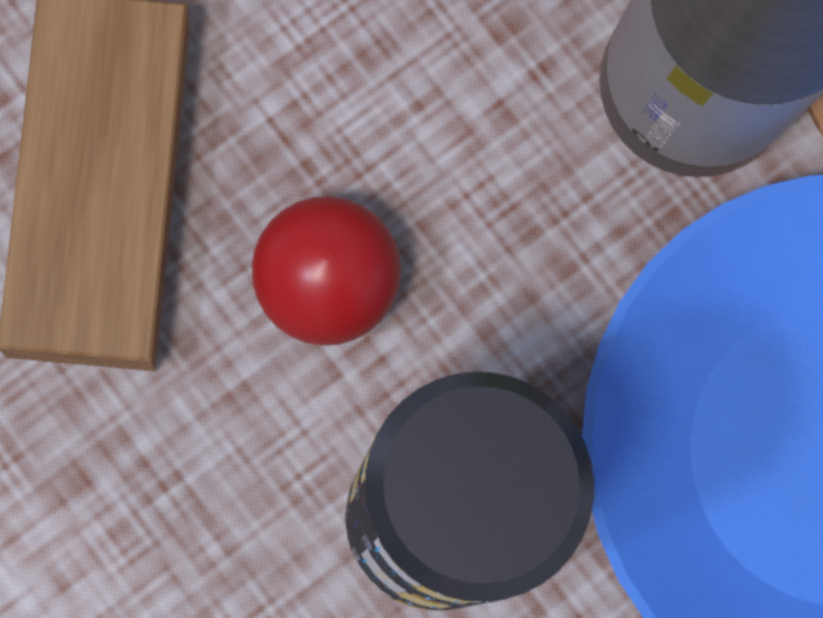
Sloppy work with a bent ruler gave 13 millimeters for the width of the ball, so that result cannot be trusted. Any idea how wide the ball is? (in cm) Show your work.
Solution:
Depth ~ 58.9 cm
Opposite edges: (254, 258), (398, 283)
Apparent size = sqrt((398 - 254)**2 + (283 - 258)**2) = 146 px
Focal length ~ 2090 px
True size = depth * apparent size / focal length = 58.9 * 146 / 2090 = 4.1 cm
